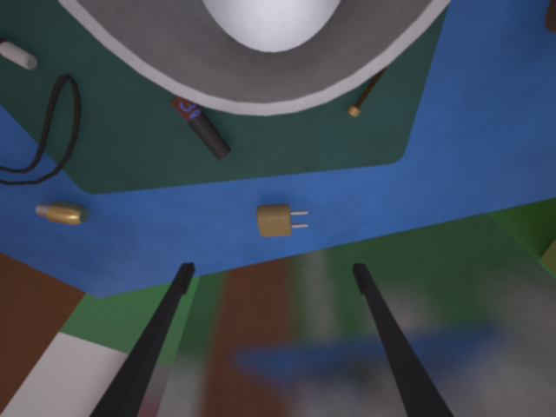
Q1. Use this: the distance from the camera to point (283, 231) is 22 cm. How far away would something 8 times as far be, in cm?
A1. 176 cm.

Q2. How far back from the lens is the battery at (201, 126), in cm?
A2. Approximately 15.3 cm.

